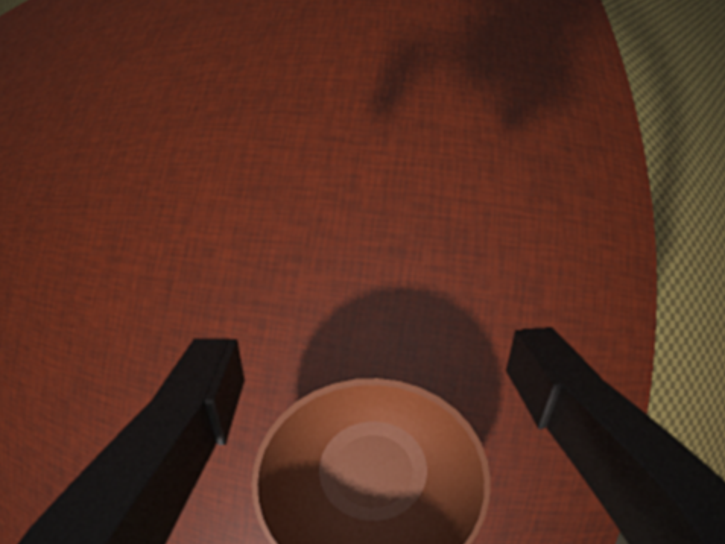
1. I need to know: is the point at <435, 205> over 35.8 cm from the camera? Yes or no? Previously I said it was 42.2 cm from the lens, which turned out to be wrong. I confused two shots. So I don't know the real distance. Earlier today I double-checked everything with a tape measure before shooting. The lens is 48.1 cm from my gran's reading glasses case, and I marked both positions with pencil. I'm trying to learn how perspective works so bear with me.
No
